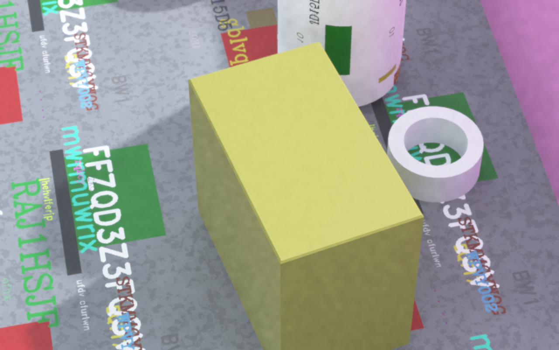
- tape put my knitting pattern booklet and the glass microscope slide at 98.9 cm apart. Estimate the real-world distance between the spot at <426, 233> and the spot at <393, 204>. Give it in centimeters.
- approx. 11.4 cm
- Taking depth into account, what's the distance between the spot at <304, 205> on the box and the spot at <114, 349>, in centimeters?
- approx. 12.9 cm
